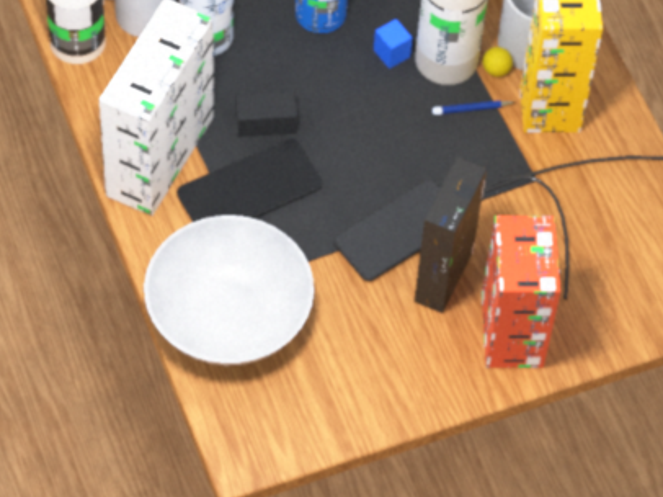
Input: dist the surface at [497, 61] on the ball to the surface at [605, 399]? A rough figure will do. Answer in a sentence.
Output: The distance from the surface at [497, 61] on the ball to the surface at [605, 399] is 3 feet.
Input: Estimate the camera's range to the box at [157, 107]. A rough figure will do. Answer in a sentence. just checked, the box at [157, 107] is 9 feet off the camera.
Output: The camera is separated from the box at [157, 107] by 9 feet.
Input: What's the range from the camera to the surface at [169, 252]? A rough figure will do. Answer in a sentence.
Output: Seen from the camera, the surface at [169, 252] lies at a depth of 9 feet.
